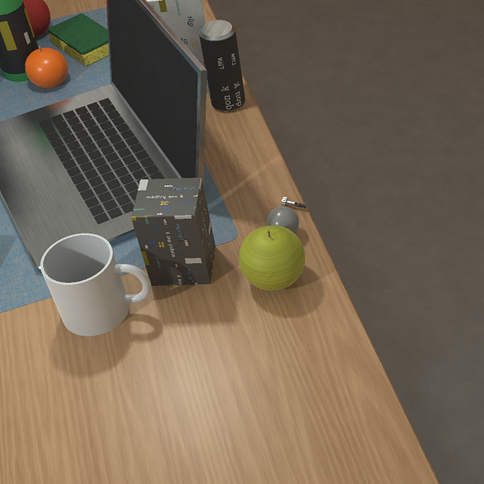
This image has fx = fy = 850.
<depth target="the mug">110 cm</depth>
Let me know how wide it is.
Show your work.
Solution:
Depth ≈ 110.0 cm (from the question)
Opposite edges: (51, 245), (124, 319)
Size in the image = √((124 - 51)² + (319 - 245)²) = 104 px
Actual size = depth · size in the image / focal length = 110.0 · 104 / 850 = 13.5 cm
